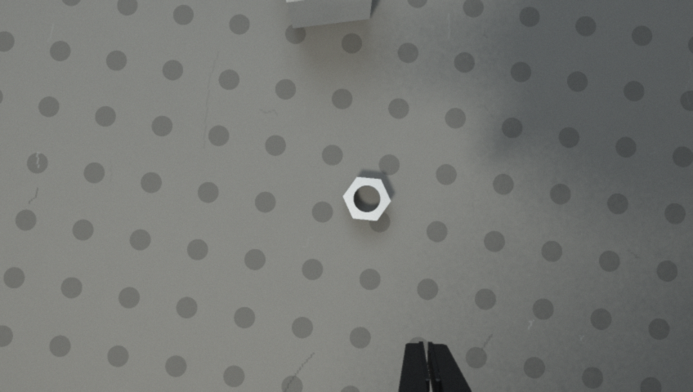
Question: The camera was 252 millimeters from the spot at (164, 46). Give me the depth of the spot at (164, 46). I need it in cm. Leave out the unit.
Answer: 25.2

